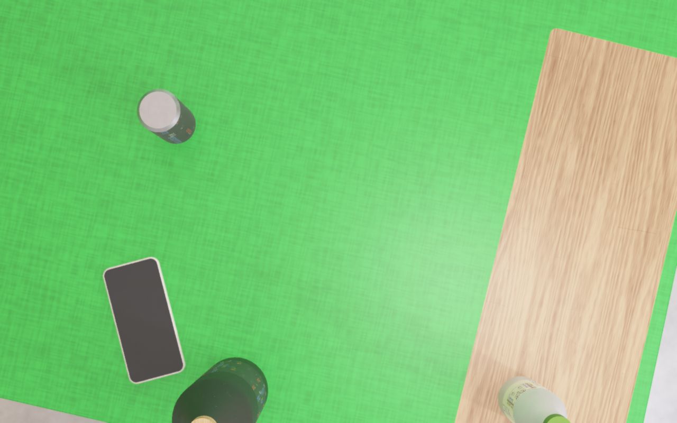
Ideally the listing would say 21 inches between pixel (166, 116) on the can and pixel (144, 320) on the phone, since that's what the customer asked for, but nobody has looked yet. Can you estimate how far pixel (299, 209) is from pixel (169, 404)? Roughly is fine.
12 inches.
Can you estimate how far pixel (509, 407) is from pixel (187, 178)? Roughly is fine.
20 inches.
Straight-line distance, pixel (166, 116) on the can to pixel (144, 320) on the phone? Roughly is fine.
11 inches.
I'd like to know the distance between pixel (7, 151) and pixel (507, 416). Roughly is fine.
29 inches.
